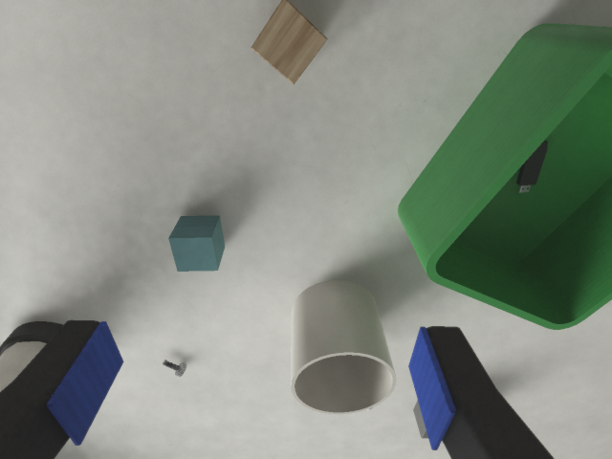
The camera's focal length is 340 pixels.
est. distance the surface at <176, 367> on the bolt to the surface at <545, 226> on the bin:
395 millimetres.
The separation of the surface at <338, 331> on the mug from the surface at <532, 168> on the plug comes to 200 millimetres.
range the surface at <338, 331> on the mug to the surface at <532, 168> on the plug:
200 millimetres.
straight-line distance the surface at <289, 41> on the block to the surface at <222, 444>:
542 millimetres.
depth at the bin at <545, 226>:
303 millimetres.
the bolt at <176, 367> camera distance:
391 millimetres.
